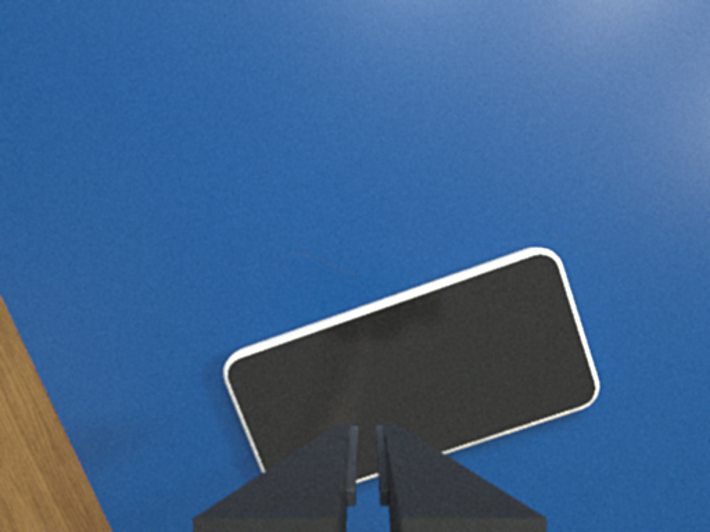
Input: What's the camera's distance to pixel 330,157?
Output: approximately 175 mm
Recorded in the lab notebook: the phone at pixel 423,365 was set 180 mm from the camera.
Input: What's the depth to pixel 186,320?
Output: approximately 188 mm
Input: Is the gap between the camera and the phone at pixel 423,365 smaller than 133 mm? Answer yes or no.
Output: no
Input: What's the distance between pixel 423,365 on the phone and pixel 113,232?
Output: approximately 150 mm
